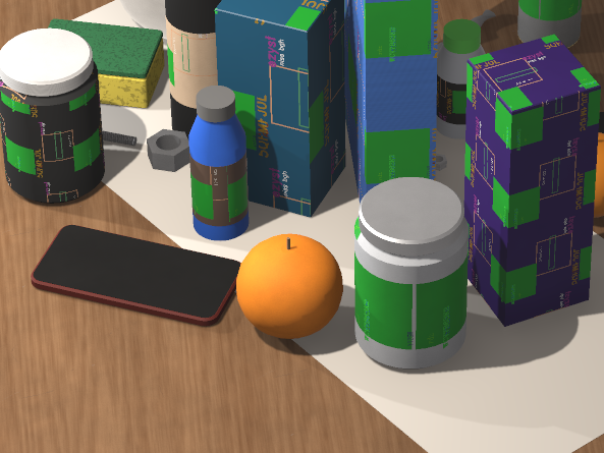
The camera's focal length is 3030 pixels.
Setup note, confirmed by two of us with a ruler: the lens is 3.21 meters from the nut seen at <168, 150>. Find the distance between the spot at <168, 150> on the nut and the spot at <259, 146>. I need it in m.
Straight line: 0.13 meters.
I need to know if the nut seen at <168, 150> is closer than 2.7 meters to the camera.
no
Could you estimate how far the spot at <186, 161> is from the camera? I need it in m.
3.22 meters.
